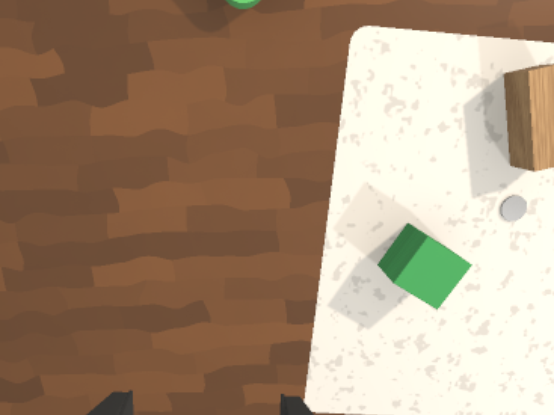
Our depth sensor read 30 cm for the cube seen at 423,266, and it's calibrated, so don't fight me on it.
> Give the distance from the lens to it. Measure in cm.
According to the information above, 30 cm.
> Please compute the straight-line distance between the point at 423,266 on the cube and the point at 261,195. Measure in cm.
It comes to 11.1 cm.
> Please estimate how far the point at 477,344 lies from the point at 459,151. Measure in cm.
It comes to 14.4 cm.
